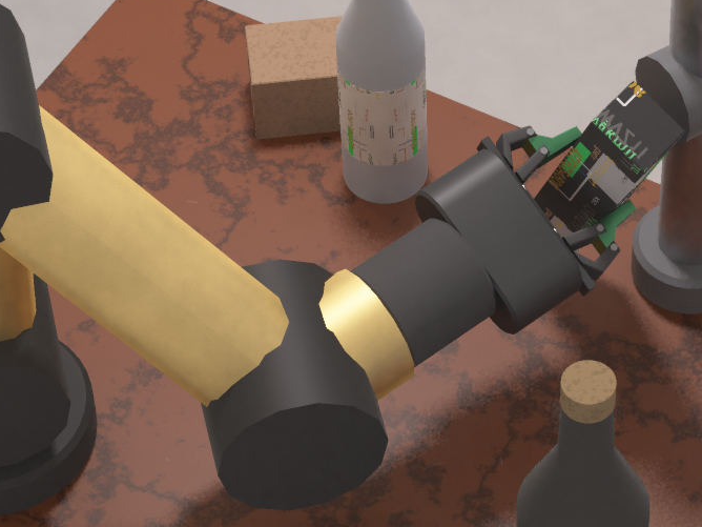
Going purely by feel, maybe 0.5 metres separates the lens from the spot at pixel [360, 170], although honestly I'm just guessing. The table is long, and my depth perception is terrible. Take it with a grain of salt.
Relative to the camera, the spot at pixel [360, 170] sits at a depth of 2.1 metres.
